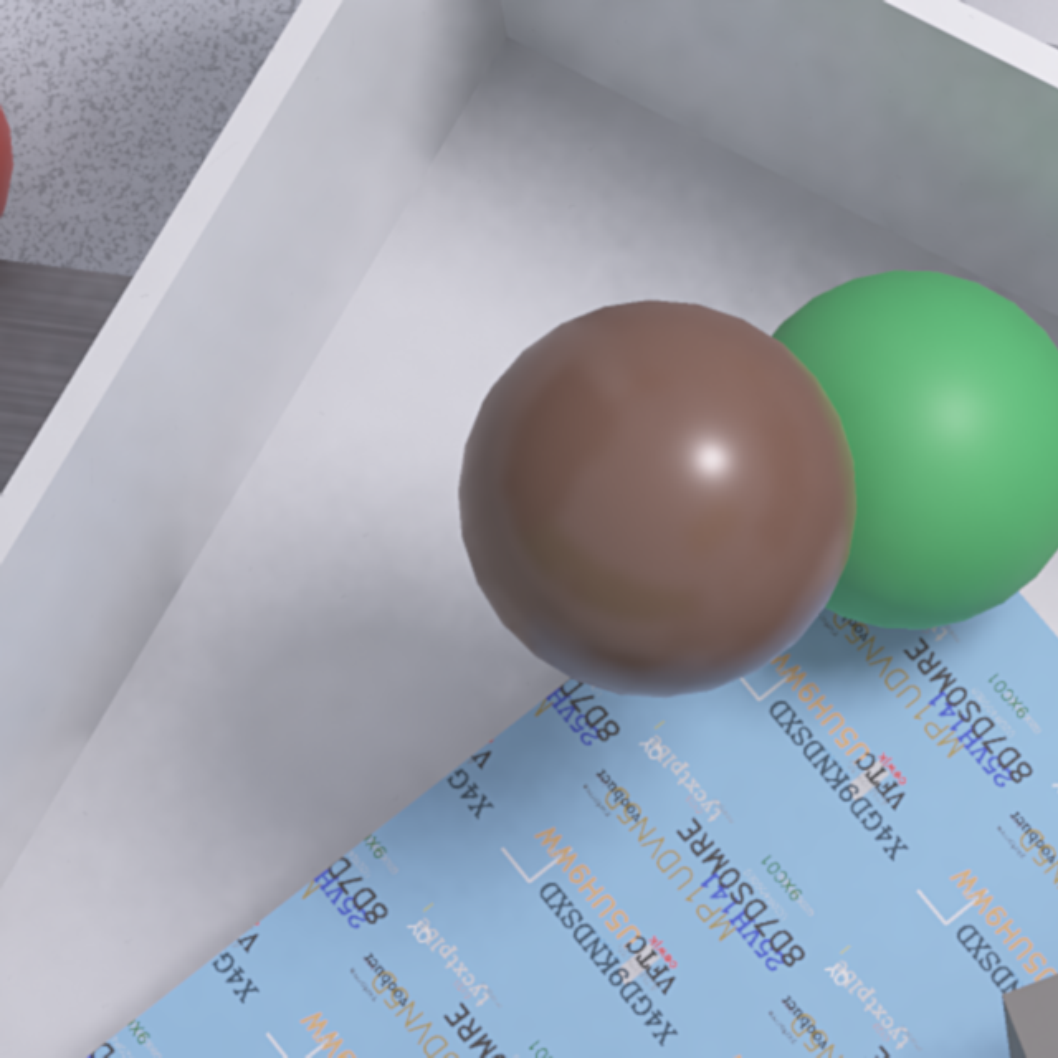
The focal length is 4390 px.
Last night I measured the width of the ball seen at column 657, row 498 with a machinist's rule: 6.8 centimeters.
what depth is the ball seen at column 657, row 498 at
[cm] 73.1 cm
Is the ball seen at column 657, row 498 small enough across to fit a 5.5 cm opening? no
